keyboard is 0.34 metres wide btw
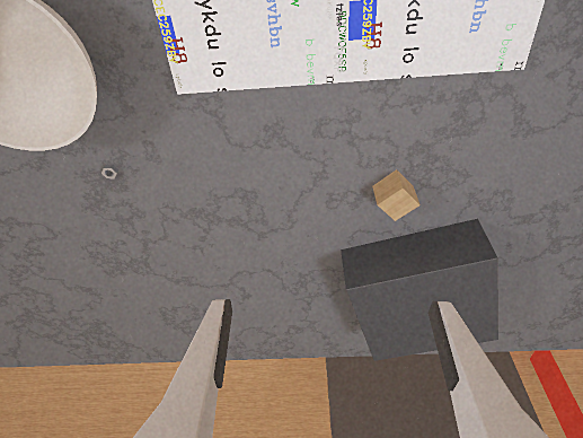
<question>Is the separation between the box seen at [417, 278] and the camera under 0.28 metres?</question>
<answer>No.</answer>
